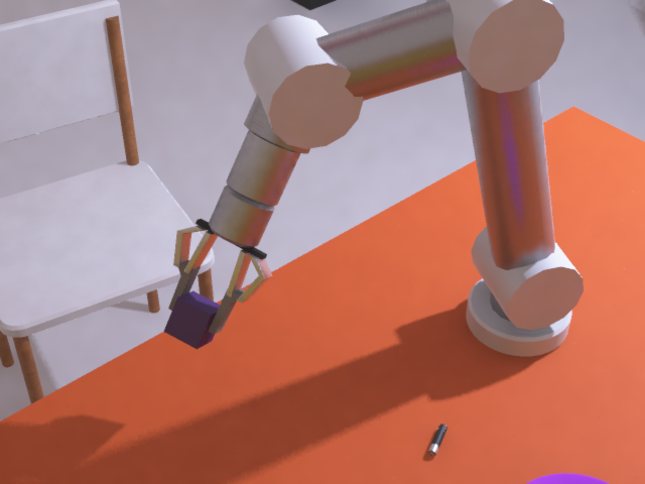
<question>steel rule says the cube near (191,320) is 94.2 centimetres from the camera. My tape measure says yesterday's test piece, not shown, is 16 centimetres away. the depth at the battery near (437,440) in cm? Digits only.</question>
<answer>96.7</answer>
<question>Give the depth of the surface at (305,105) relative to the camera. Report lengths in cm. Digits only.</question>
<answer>86.4</answer>
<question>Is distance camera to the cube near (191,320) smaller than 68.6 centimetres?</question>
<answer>no</answer>
